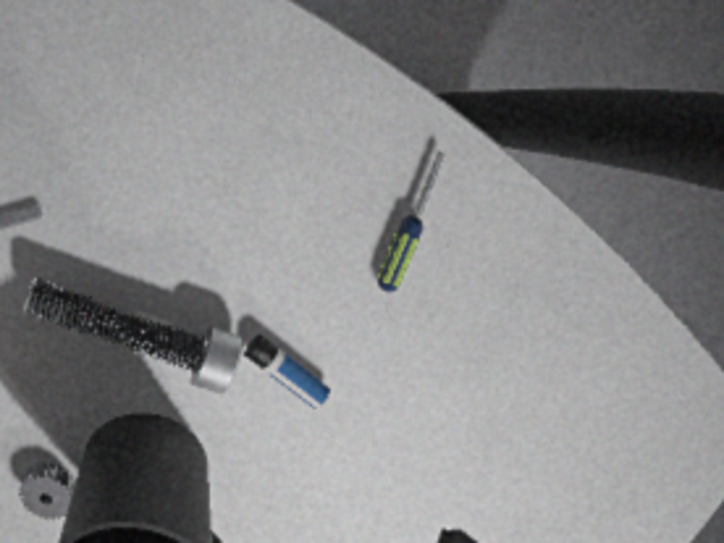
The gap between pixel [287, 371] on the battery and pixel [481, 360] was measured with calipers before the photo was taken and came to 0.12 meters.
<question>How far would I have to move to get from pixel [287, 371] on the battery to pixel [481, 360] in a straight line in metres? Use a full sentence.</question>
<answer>From pixel [287, 371] on the battery to pixel [481, 360] it is 0.12 meters.</answer>
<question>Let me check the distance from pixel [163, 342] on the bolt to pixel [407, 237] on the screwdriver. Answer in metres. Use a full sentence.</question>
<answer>The straight-line distance between pixel [163, 342] on the bolt and pixel [407, 237] on the screwdriver is 0.129 meters.</answer>
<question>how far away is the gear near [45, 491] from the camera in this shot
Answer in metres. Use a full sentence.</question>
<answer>In camera coordinates, the gear near [45, 491] has a depth of 0.256 meters.</answer>
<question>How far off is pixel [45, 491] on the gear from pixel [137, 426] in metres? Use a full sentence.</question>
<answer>The direct distance between pixel [45, 491] on the gear and pixel [137, 426] works out to 0.072 meters.</answer>
